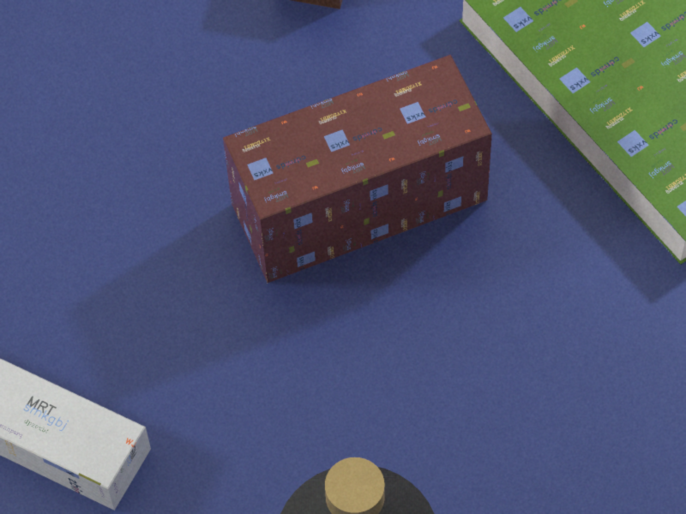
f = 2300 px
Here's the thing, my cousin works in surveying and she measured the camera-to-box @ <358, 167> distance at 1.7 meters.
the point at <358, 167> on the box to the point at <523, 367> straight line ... 0.2 meters.
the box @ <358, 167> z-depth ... 1.7 meters.
